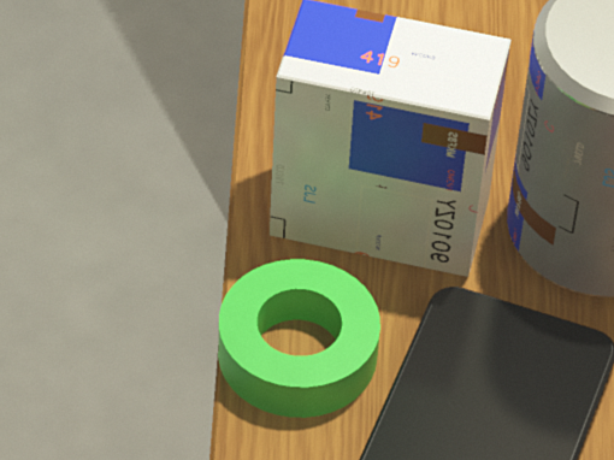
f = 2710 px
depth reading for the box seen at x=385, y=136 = 100cm
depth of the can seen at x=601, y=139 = 98cm
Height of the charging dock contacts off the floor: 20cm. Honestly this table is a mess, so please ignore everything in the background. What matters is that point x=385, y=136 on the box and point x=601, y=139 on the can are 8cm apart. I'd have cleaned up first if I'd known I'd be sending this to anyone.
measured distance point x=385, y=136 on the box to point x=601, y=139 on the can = 8cm
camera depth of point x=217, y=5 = 197cm
